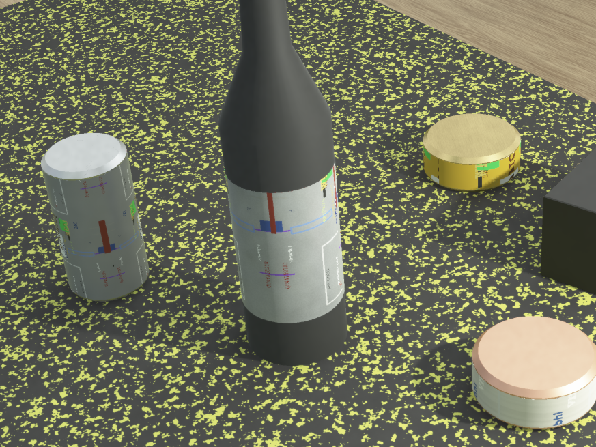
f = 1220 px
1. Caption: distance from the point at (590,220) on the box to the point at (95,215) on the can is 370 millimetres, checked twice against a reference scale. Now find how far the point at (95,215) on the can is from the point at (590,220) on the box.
370 millimetres
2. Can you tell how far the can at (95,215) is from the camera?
926 millimetres
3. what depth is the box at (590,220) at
900 millimetres
